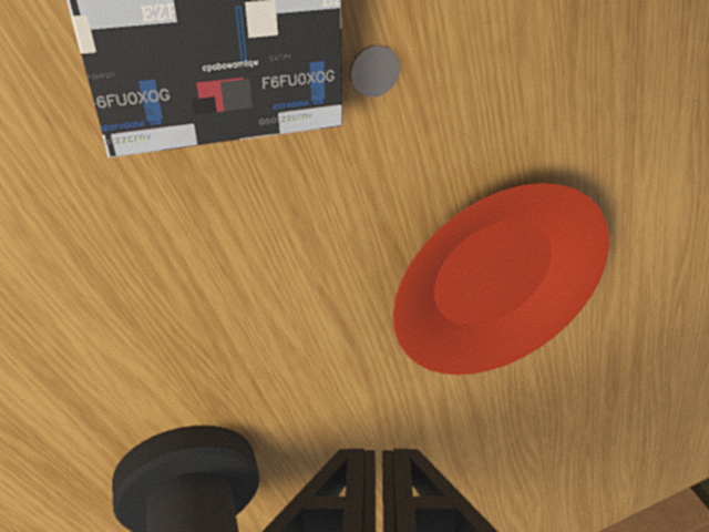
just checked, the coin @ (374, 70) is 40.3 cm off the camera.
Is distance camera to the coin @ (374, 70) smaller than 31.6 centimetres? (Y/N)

N

